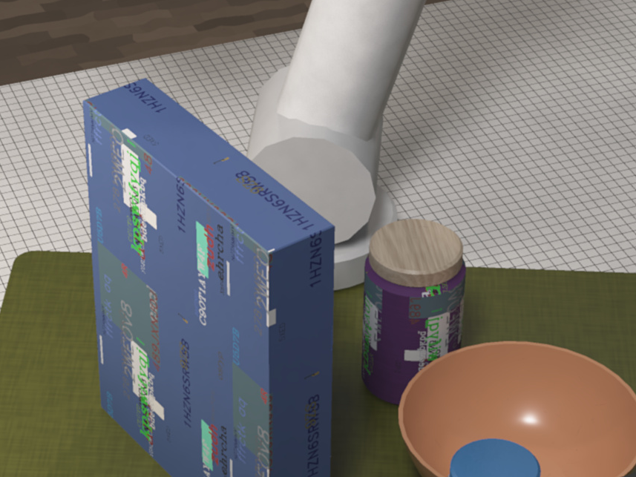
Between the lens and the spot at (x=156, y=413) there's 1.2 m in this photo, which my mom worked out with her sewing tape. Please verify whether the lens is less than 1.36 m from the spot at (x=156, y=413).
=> Yes.
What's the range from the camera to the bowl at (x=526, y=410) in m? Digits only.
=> 1.24
